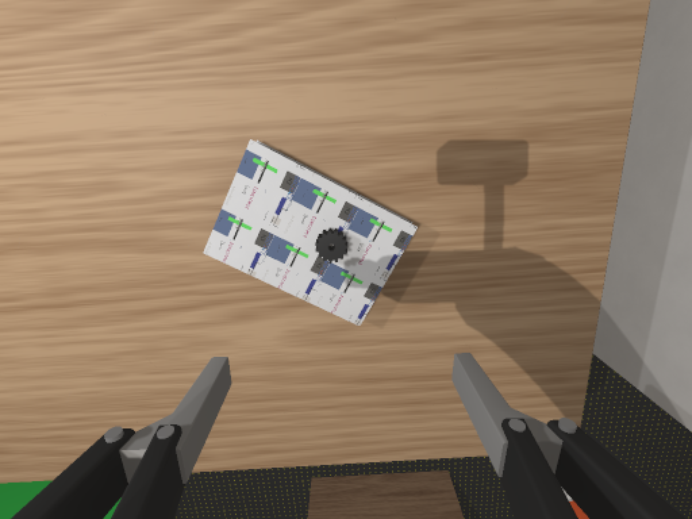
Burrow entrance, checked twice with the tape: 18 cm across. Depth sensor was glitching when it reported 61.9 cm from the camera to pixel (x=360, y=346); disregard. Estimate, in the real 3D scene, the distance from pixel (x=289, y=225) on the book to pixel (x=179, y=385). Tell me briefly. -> About 25.7 cm.
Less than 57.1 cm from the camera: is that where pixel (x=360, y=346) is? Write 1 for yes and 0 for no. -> 1
